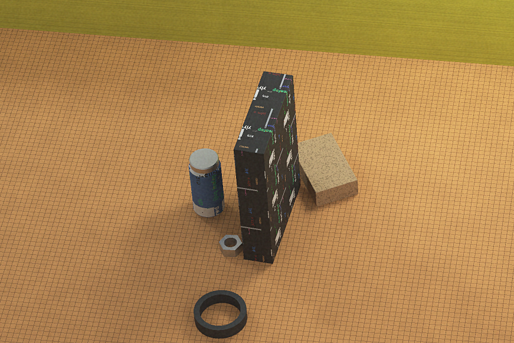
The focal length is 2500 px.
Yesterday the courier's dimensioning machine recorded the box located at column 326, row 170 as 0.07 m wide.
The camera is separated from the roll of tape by 3.39 m.
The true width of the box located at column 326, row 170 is 0.07 m.
